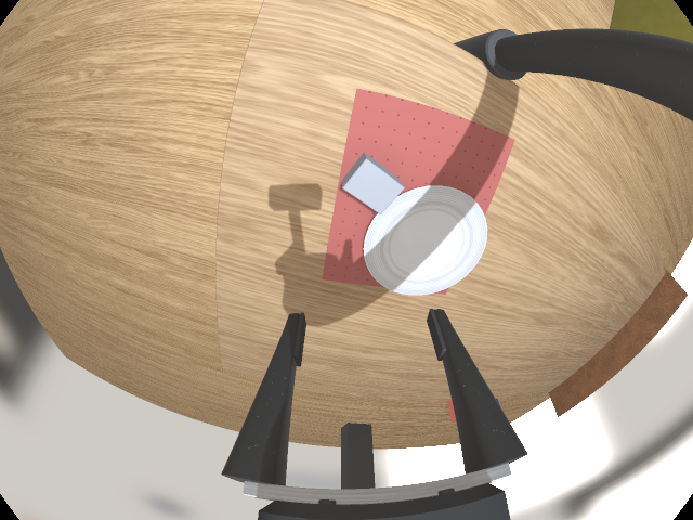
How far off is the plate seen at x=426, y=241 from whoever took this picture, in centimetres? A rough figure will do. 49 cm
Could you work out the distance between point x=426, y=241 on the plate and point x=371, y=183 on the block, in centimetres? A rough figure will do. 18 cm
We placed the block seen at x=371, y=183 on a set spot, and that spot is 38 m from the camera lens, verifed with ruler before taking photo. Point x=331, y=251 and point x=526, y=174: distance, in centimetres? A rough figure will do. 42 cm
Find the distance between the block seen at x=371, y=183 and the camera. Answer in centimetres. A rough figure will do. I think there's been a mix-up: it looks like 38 cm, not 38 m.
